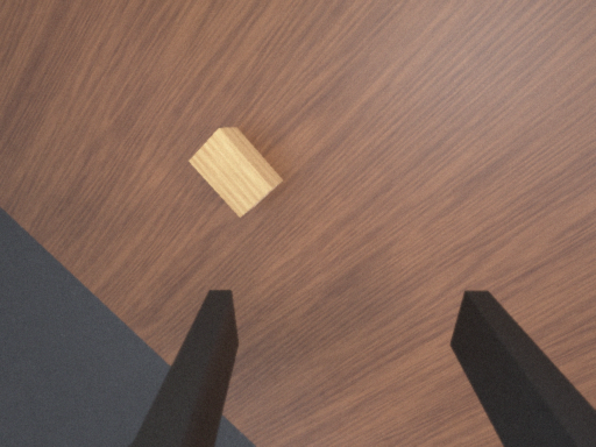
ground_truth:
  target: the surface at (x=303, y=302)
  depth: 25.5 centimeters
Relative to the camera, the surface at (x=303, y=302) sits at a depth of 25.5 centimeters.
